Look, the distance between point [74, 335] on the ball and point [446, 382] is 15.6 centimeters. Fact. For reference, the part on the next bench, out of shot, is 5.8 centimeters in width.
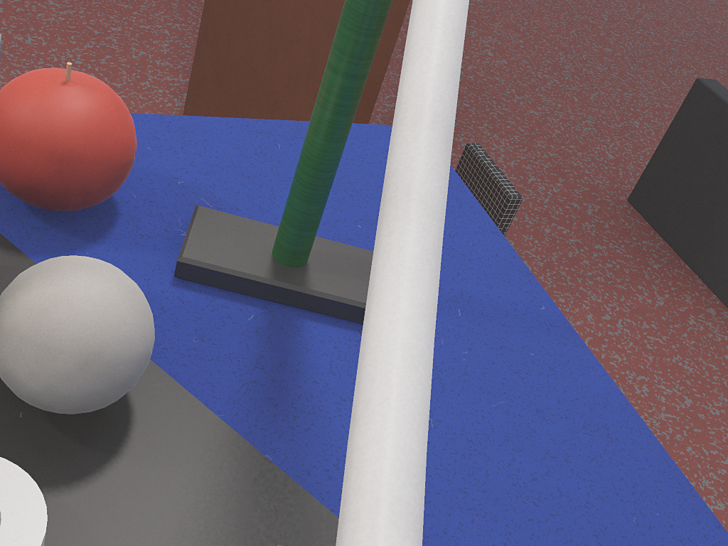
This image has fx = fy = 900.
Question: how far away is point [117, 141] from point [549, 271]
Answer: About 142.7 centimeters

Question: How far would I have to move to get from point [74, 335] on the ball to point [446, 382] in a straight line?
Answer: 15.6 centimeters

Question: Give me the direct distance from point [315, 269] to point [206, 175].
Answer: About 8.6 centimeters

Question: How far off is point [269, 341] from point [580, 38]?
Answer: About 261.8 centimeters

